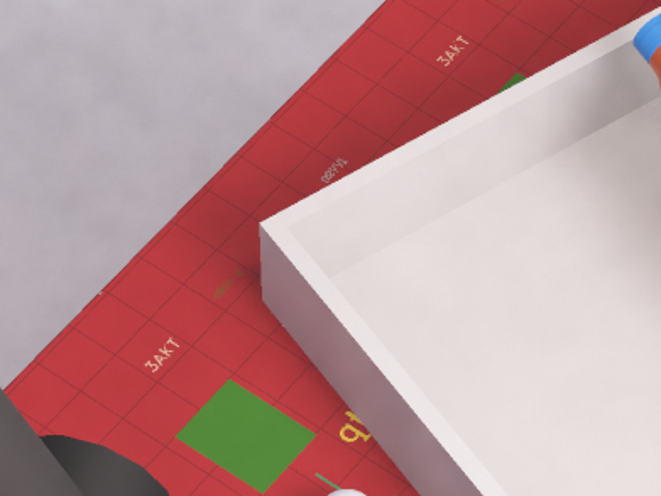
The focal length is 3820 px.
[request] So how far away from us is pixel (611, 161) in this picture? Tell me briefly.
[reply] Around 2.27 m.
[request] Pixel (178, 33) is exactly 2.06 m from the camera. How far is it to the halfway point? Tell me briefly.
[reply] Going by the figure you gave, it's 1.03 m.
